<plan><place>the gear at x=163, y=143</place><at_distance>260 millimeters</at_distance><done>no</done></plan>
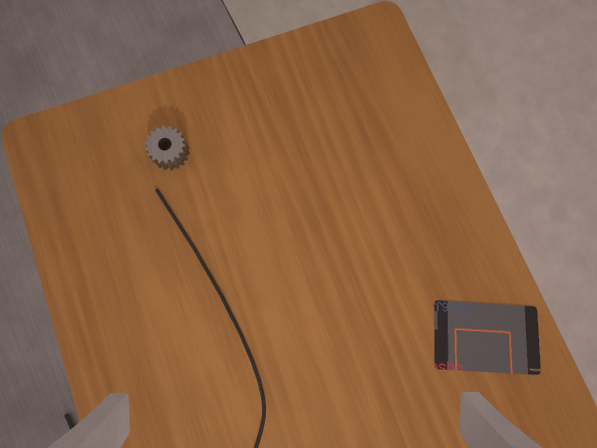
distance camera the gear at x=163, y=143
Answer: Depth: 354 millimeters.
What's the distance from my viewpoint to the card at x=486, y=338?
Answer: Estimated at 341 millimeters.
